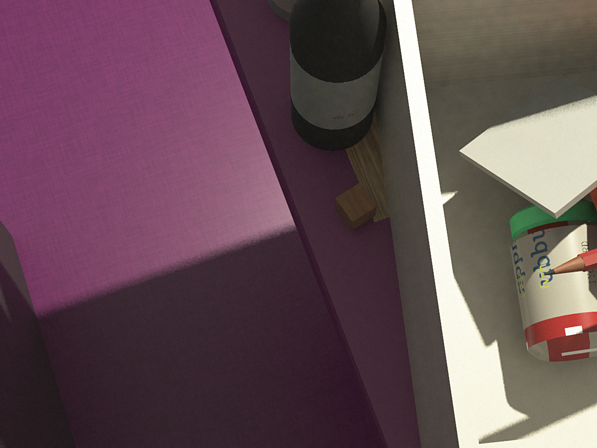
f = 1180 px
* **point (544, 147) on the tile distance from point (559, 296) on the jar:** 3.9 inches
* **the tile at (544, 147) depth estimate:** 30.2 inches
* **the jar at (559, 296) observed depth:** 29.5 inches
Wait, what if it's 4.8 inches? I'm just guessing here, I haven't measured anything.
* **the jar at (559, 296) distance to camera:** 29.5 inches
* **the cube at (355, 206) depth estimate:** 32.1 inches
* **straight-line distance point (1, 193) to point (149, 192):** 8.1 inches
